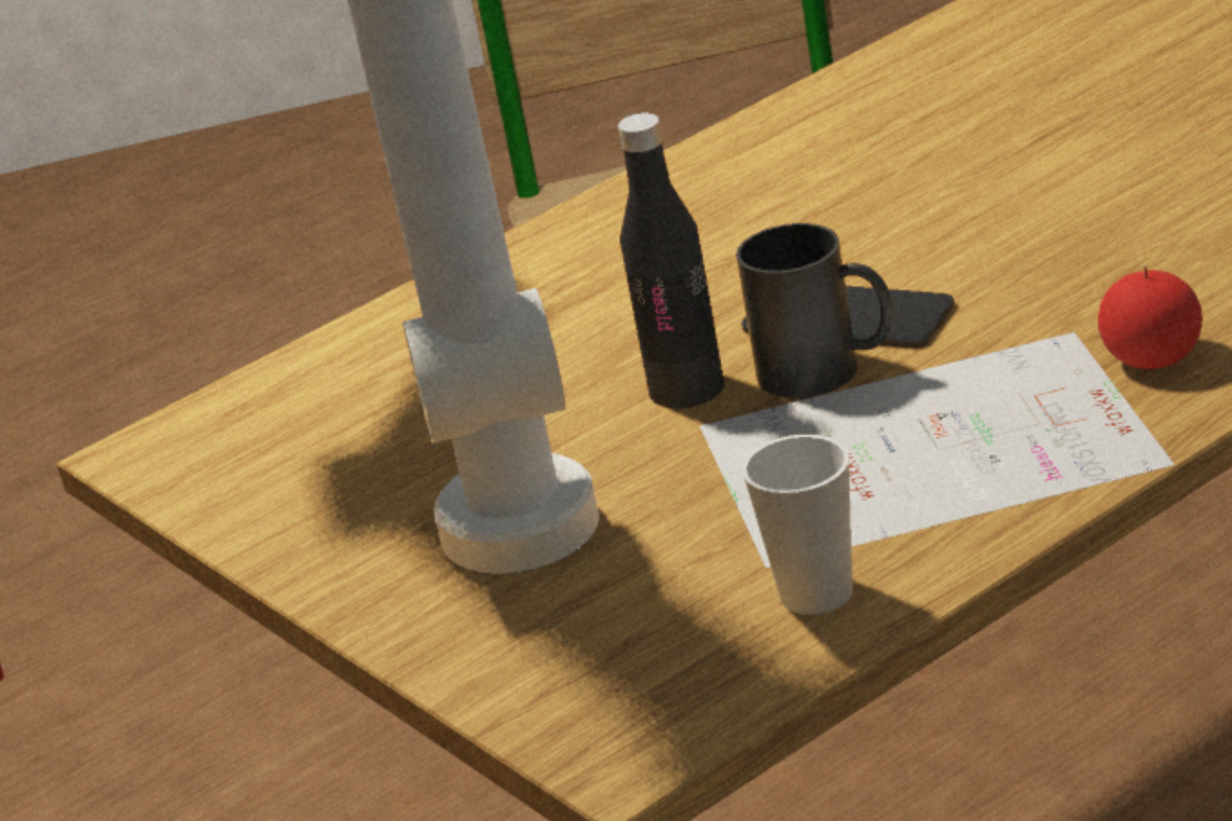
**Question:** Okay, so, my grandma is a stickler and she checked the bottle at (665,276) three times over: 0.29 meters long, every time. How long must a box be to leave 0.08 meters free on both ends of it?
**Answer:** 0.45 meters

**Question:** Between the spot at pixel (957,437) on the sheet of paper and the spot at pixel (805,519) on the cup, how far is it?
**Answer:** 0.31 meters

